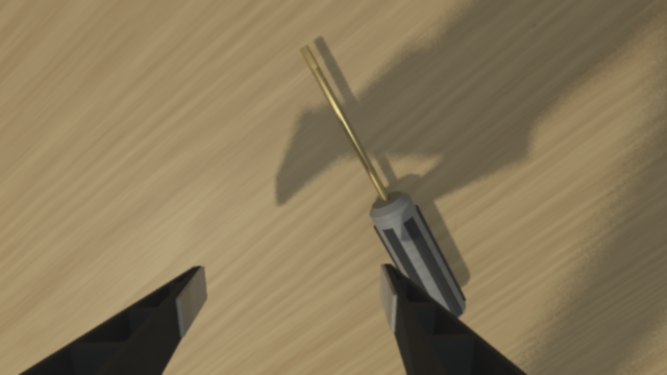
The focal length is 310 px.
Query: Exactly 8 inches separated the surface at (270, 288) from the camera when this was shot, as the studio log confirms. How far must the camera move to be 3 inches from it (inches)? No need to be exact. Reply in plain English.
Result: That comes to 5 inches.
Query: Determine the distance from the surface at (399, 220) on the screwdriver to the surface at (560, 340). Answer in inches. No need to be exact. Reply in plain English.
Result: Straight line: 6 inches.
